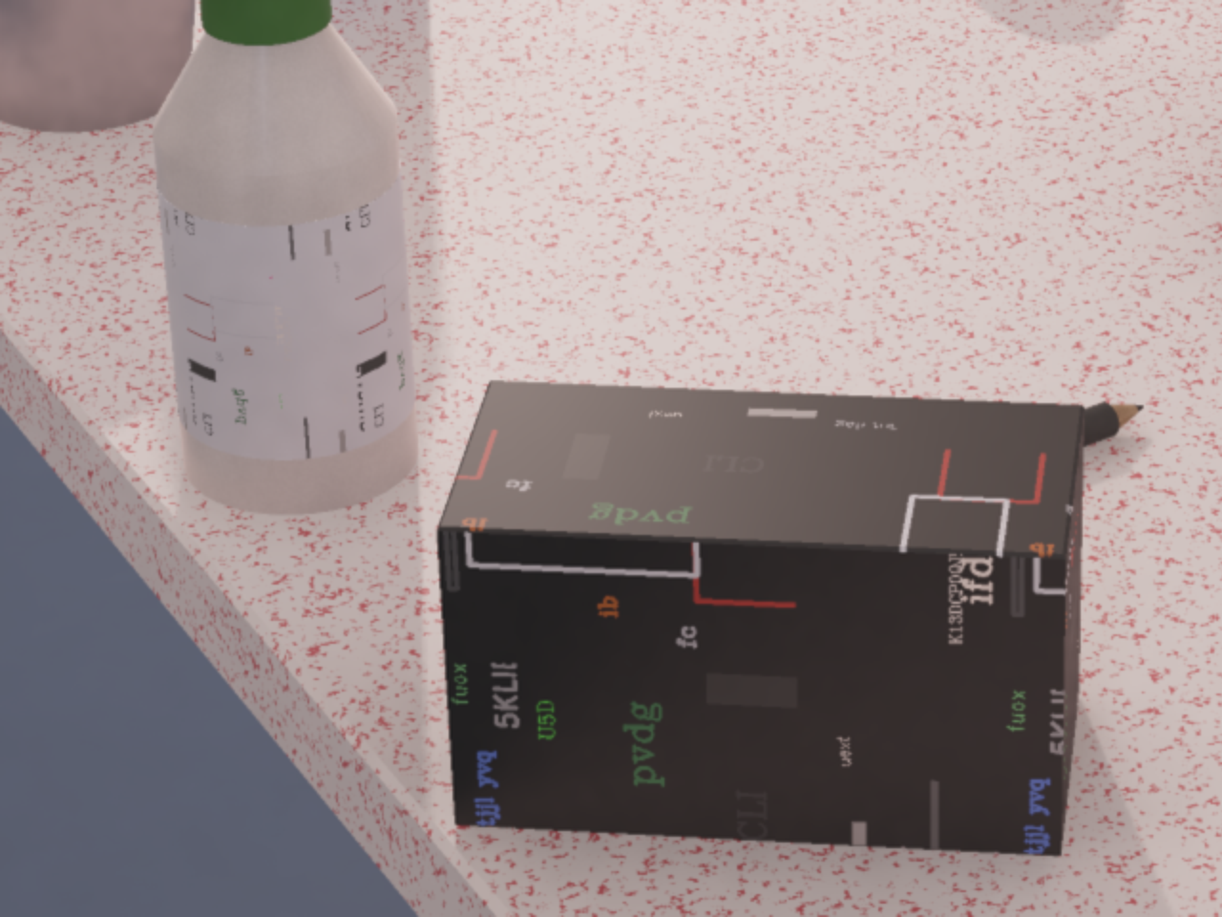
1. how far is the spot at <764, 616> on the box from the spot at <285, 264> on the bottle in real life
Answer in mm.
178
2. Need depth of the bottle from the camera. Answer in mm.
1052
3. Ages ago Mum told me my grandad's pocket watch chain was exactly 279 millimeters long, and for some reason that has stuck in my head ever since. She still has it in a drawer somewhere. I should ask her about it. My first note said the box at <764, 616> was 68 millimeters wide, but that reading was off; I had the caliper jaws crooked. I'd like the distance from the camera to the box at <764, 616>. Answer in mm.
935
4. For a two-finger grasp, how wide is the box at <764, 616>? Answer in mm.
132
